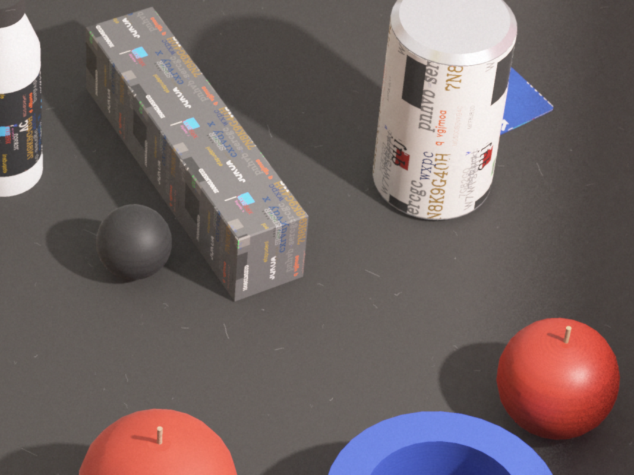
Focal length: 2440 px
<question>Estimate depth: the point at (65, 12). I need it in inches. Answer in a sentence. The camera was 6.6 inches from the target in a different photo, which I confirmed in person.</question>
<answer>The point at (65, 12) is at a depth of 56.5 inches.</answer>
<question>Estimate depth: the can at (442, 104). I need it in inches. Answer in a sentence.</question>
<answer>The distance between the lens and the can at (442, 104) is 50 inches.</answer>
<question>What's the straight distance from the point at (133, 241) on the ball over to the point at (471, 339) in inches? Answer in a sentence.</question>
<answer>Measured in 3D, the distance from the point at (133, 241) on the ball to the point at (471, 339) is 7.2 inches.</answer>
